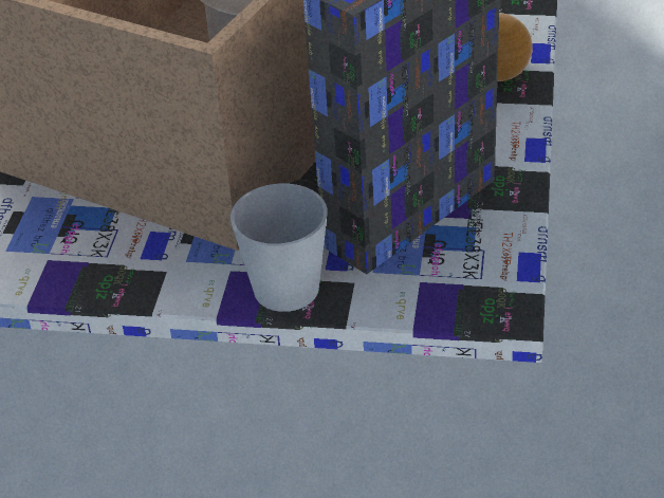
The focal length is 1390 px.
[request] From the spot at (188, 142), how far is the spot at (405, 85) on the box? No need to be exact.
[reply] Approximately 21 centimetres
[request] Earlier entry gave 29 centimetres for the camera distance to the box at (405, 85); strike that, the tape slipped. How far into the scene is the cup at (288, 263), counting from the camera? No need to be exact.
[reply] Approximately 119 centimetres
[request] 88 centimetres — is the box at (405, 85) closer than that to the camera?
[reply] No
